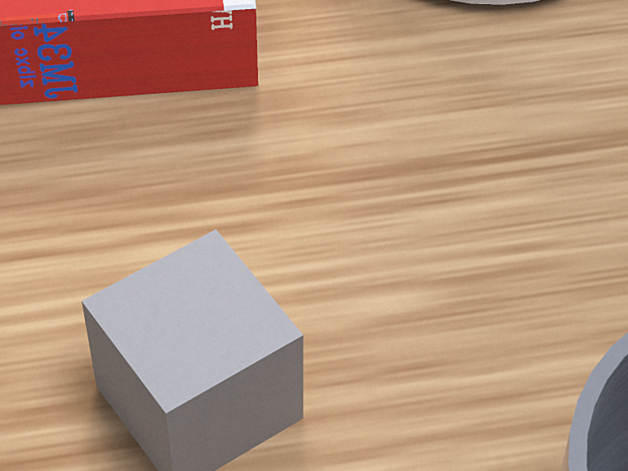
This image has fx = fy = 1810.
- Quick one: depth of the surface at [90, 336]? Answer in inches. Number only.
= 15
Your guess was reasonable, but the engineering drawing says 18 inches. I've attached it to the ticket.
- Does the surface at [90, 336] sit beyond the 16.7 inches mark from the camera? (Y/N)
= Y
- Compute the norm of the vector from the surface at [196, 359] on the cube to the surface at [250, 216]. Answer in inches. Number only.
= 3.3
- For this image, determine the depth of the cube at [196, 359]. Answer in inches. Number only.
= 17.2
